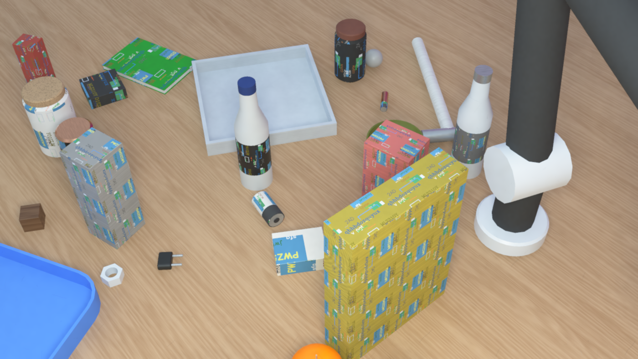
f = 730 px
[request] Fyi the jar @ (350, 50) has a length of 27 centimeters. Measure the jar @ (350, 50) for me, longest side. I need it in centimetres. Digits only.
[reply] 27
